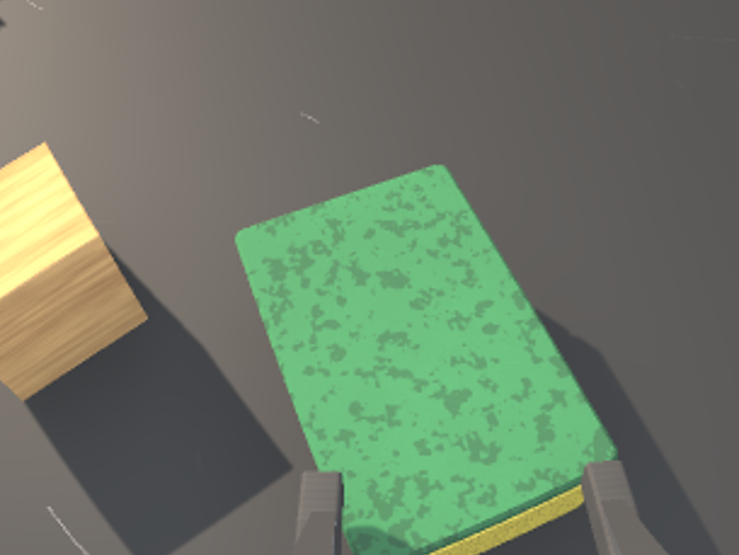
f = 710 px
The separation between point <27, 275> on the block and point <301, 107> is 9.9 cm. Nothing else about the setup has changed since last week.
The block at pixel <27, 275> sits 13.3 cm from the camera.
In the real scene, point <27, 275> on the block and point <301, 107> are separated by 9.9 cm, point to point.
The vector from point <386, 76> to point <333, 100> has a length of 1.9 cm.
